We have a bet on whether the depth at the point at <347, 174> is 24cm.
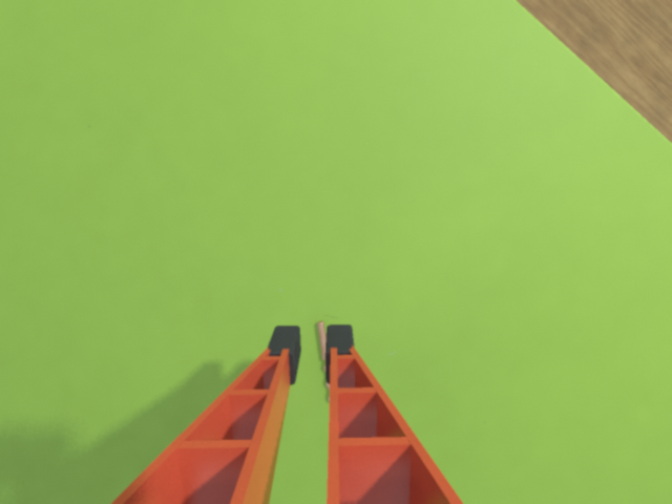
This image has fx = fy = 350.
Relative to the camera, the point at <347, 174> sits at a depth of 20cm.
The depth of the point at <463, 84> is 19cm.
